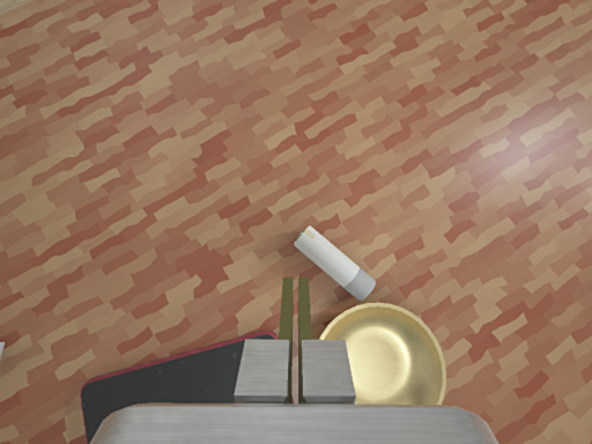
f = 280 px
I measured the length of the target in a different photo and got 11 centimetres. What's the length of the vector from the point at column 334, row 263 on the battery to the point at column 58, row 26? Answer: Approx. 33.5 centimetres.
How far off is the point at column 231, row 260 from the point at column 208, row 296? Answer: Approx. 3.5 centimetres.
